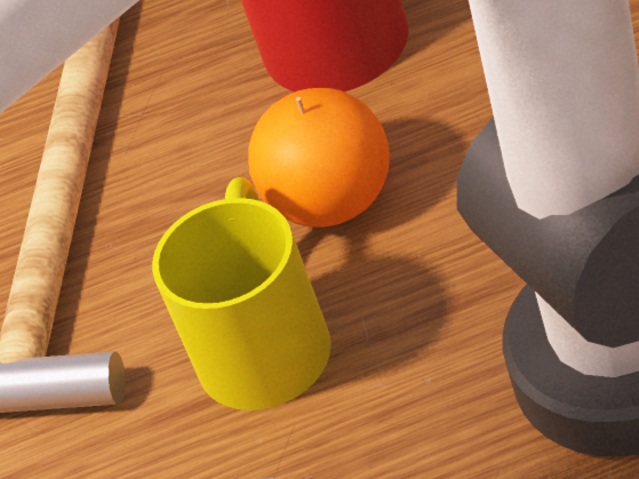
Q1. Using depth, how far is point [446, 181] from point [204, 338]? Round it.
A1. ~7 inches

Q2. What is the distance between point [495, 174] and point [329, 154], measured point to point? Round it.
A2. Looks like 7 inches.

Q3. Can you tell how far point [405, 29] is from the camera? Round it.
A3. Around 54 inches.

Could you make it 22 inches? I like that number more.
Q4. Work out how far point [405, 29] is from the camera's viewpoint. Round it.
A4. Looks like 54 inches.

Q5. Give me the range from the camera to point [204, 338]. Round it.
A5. Estimated at 47 inches.

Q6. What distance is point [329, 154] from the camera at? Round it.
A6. 49 inches, roughly.

